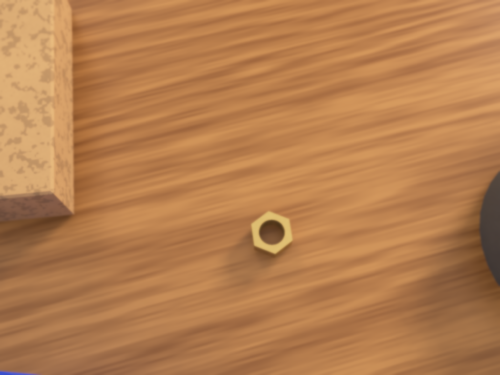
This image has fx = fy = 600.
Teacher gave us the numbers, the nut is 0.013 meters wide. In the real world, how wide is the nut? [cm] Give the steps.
Real size = 1.3 cm, as given
There's nothing to calculate: the width is 1.3 cm.
